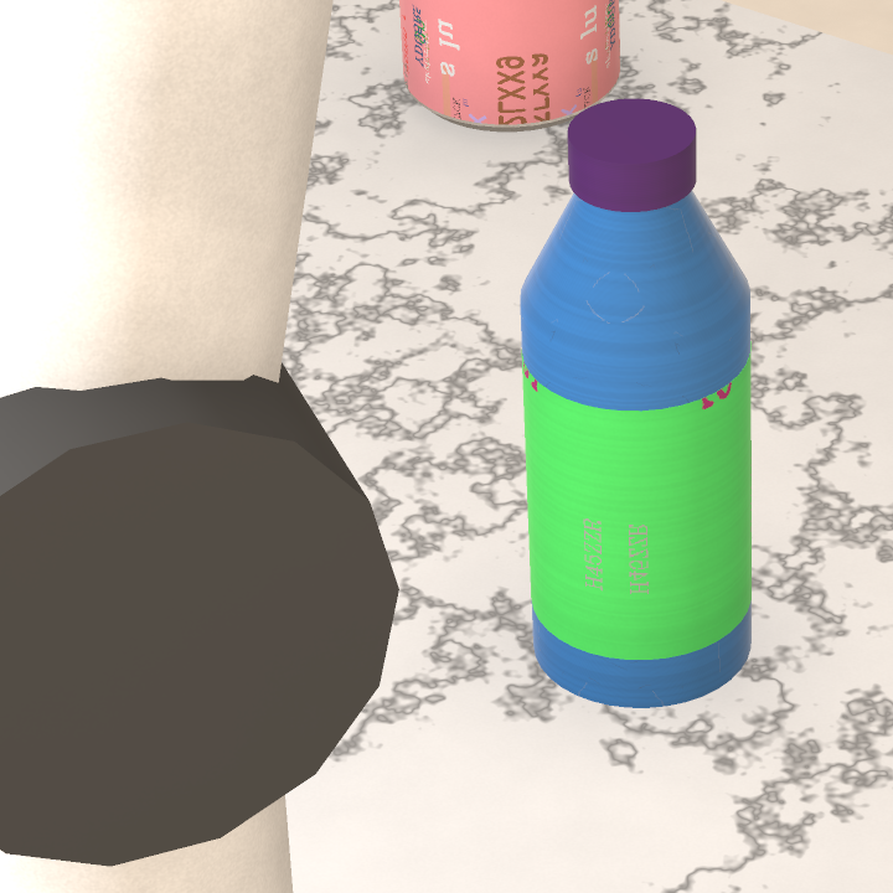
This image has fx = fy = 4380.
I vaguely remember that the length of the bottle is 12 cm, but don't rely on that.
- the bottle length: 16 cm
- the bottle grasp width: 5 cm
